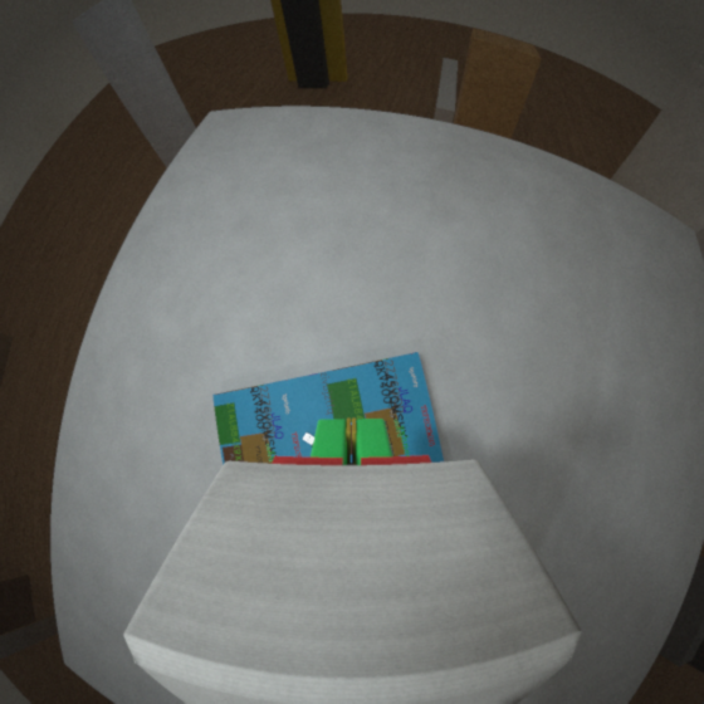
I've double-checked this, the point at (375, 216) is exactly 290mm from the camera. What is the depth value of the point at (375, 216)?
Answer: 290mm
